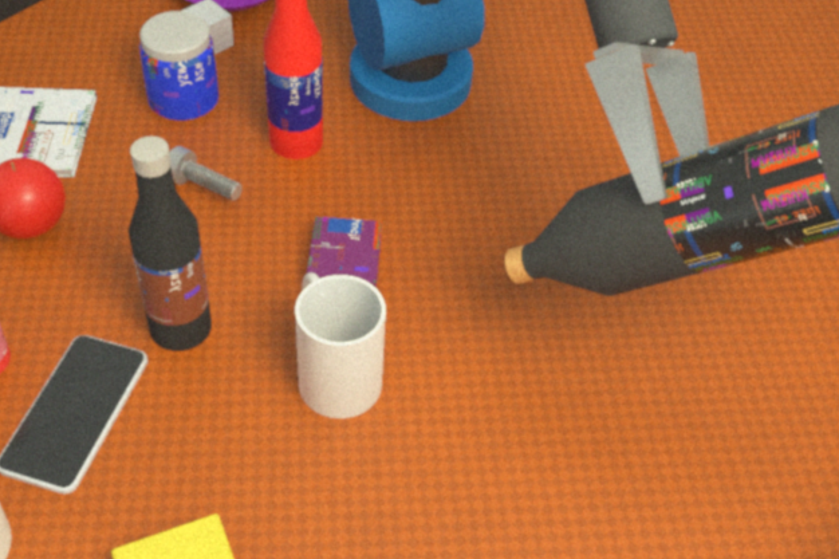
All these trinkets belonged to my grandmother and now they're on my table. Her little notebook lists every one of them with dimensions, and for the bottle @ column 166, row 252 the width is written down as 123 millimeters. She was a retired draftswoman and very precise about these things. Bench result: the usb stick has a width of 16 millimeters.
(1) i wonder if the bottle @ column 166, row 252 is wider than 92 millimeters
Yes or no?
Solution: Yes.
